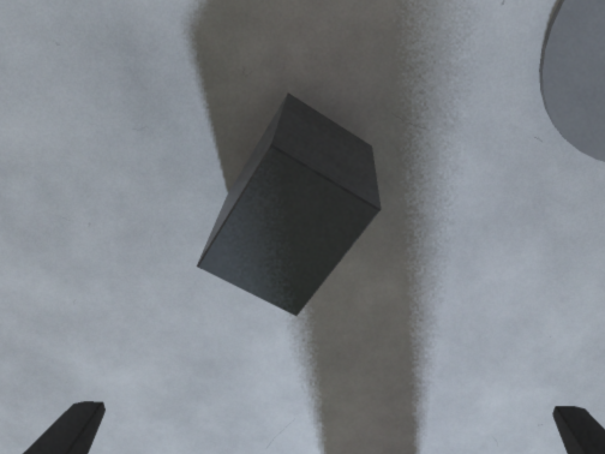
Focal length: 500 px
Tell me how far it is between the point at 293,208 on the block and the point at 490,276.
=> Just about 5.2 inches.
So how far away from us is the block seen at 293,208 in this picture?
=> It's about 6.7 inches away.
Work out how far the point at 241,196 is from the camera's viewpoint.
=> 6.7 inches or so.
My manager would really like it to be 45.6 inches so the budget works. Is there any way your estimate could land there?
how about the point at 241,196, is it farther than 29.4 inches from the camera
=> No.
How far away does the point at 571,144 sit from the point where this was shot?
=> About 8.3 inches from the camera.
